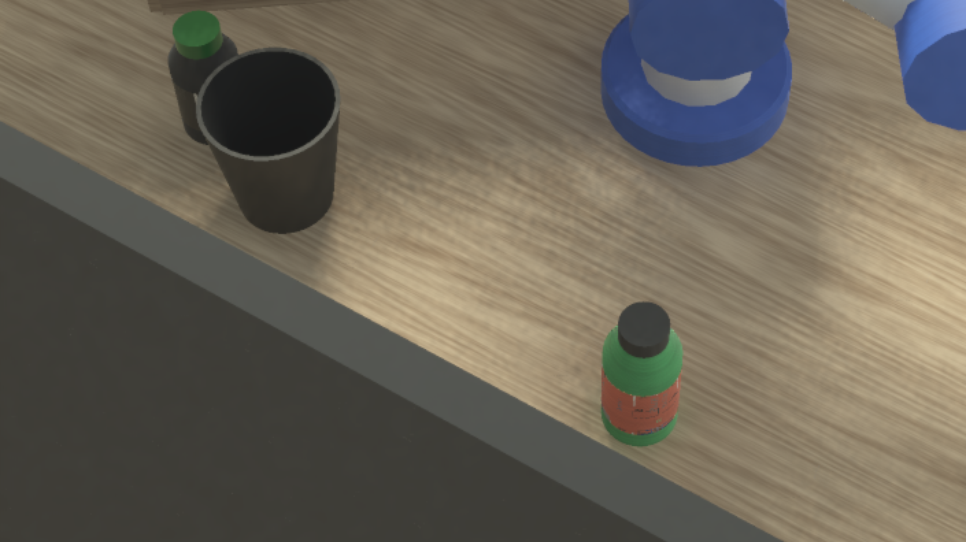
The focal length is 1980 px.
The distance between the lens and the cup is 1298 mm.
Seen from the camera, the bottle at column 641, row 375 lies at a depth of 1141 mm.
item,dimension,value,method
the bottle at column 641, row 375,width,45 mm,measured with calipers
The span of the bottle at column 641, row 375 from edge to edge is 45 mm.
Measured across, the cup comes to 85 mm.
